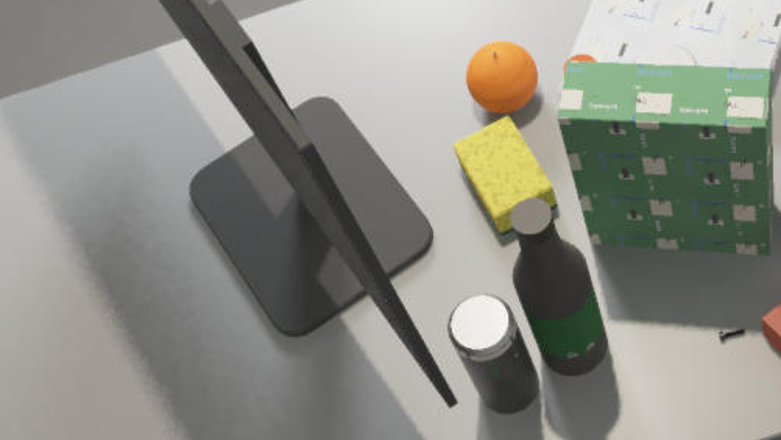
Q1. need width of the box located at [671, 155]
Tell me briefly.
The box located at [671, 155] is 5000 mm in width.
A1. About 162 mm, going by the photo. Is 5000 mm a typo?

